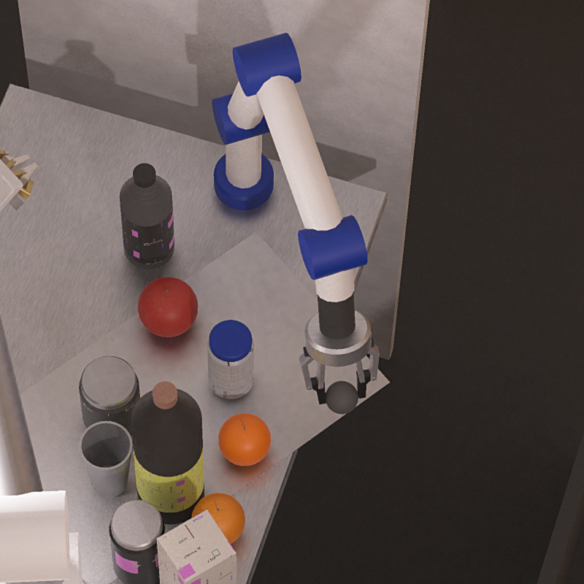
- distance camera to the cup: 3.7 meters
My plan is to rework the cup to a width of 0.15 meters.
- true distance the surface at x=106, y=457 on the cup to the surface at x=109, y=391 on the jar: 0.1 meters
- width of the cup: 0.06 meters
